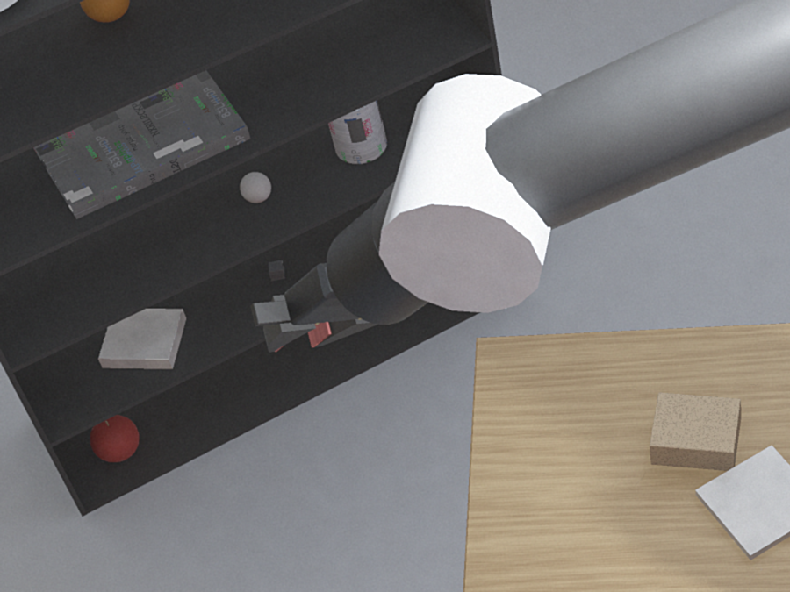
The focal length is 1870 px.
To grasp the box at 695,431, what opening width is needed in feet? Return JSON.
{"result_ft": 0.3}
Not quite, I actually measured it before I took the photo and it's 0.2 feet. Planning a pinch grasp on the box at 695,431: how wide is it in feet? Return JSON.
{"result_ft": 0.2}
